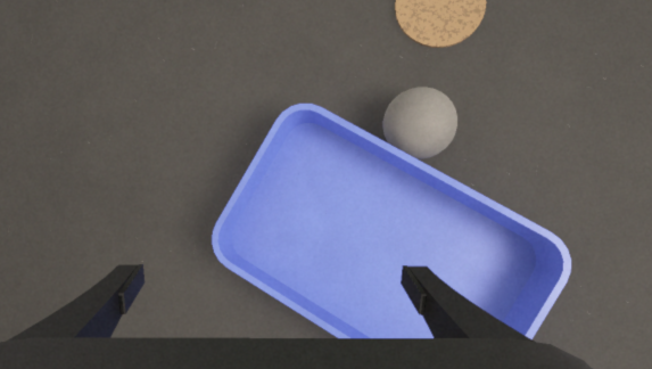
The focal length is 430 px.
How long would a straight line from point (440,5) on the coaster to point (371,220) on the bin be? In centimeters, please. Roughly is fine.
around 24 centimetres
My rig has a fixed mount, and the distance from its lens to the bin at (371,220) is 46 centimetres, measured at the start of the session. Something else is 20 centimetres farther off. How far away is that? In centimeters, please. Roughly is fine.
66 centimetres
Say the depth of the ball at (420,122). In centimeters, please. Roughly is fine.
around 40 centimetres
